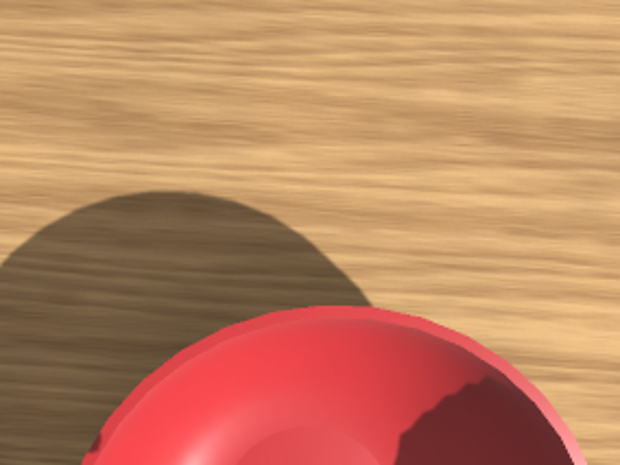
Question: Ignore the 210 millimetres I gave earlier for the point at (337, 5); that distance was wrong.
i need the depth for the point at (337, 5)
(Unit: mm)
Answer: 199

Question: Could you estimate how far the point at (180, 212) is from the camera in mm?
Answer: 189

